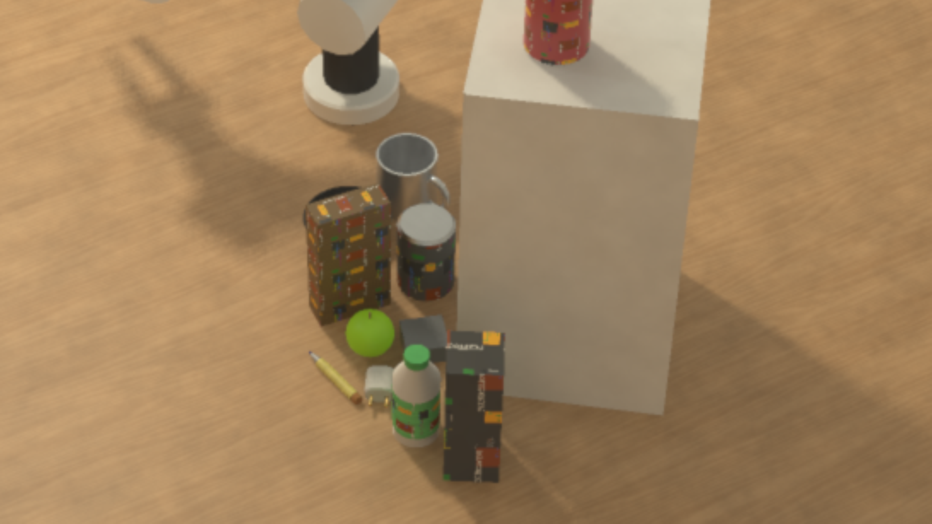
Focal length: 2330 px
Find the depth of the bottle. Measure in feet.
9 ft.
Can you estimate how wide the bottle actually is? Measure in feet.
0.2 ft.
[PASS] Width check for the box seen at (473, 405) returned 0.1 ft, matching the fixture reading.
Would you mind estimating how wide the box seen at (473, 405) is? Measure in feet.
0.1 ft.
